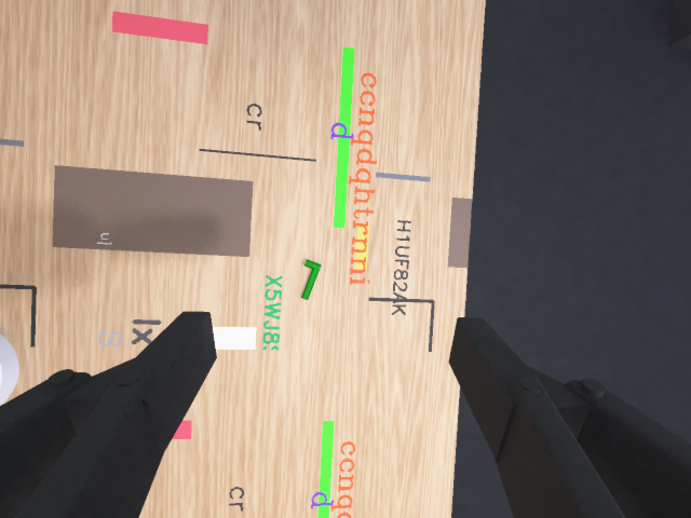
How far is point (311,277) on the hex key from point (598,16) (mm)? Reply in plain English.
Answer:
From point (311,277) on the hex key to point (598,16) it is 1575 millimeters.
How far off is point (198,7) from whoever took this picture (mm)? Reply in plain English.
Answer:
The distance between the lens and point (198,7) is 310 millimeters.
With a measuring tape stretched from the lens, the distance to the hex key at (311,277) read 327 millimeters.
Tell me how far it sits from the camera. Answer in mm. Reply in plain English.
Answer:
The camera sees the hex key at (311,277) at a depth of 327 millimeters.
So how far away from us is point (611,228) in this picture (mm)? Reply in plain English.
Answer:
The distance from the camera to point (611,228) is 1208 millimeters.
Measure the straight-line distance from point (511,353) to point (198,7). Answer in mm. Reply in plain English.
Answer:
The Euclidean distance from point (511,353) to point (198,7) measures 400 millimeters.
